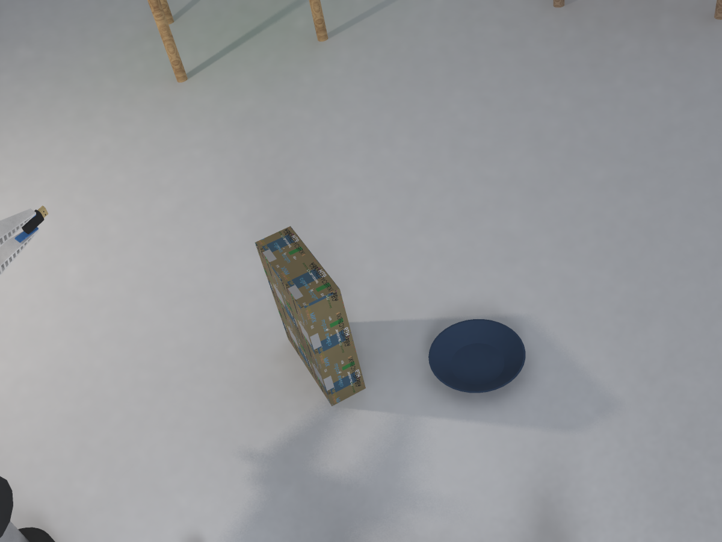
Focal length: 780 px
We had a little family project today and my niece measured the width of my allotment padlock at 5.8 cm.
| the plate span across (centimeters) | 14.1 |
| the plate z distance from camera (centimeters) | 117.9 |
